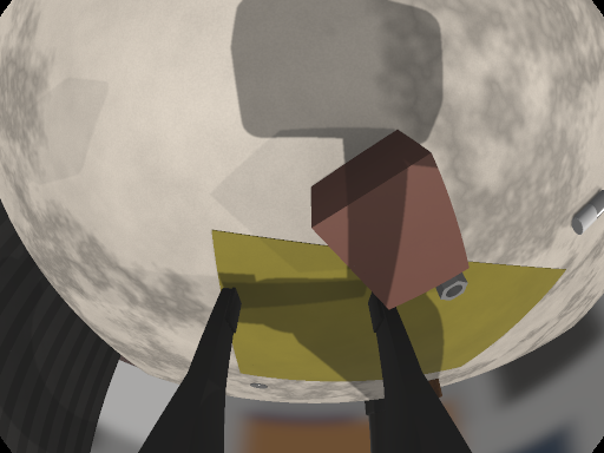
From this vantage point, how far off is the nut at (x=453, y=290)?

11 cm

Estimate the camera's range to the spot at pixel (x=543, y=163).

6.5 cm

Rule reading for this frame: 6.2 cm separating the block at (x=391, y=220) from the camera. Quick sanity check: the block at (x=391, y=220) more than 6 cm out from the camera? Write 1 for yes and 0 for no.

1

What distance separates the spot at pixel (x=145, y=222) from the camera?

9.8 cm

